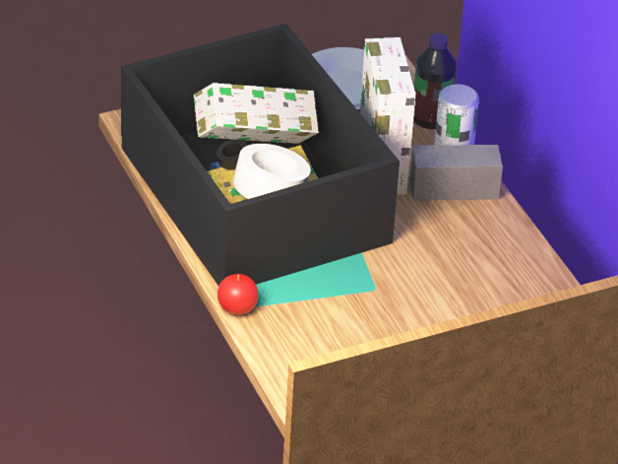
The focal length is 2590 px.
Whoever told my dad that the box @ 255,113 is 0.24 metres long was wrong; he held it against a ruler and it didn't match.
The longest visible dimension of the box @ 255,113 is 0.2 metres.
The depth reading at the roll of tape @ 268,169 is 4.15 metres.
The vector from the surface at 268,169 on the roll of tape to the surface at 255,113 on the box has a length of 0.09 metres.
